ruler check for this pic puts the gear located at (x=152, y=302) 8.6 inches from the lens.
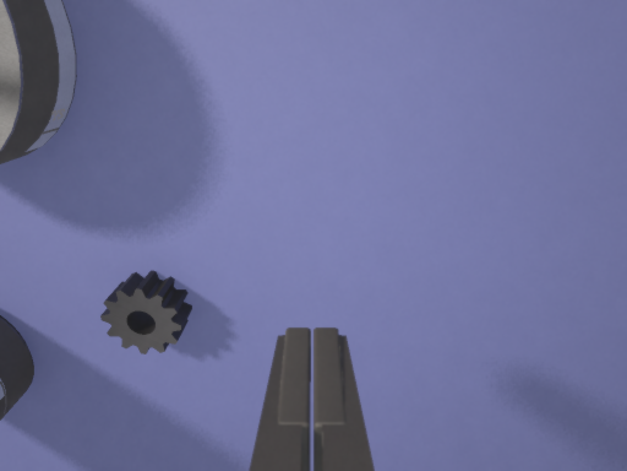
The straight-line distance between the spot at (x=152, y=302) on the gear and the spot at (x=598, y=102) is 9.6 inches.
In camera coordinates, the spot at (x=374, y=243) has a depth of 8.7 inches.
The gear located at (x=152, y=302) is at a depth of 8.6 inches.
